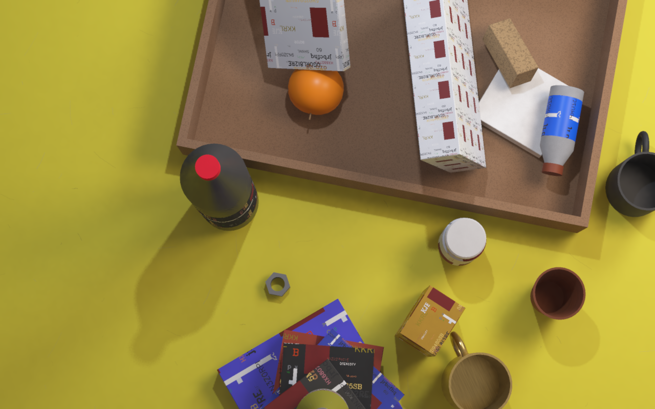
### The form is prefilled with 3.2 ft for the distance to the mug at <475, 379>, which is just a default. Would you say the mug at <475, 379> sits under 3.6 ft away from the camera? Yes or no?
no

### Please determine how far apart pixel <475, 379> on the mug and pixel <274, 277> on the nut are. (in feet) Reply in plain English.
I'd say 1.1 ft.

